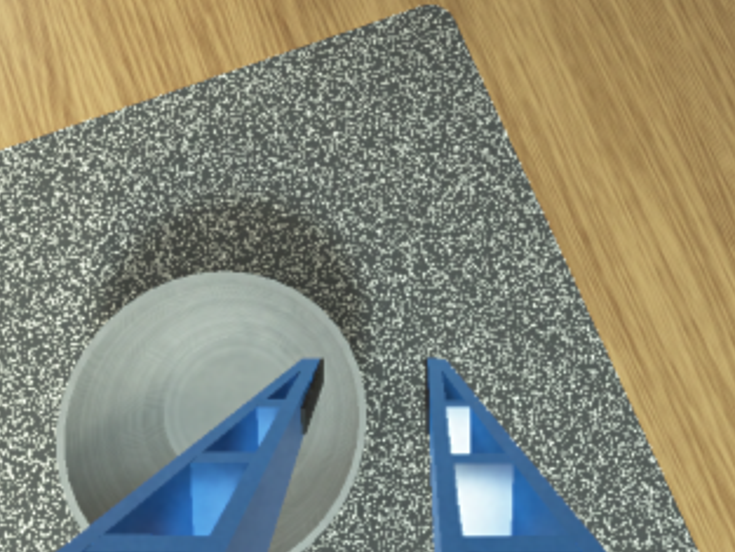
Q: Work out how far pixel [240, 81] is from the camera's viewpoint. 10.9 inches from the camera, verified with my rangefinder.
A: 10.9 inches
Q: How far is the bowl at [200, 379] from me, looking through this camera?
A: 10.5 inches
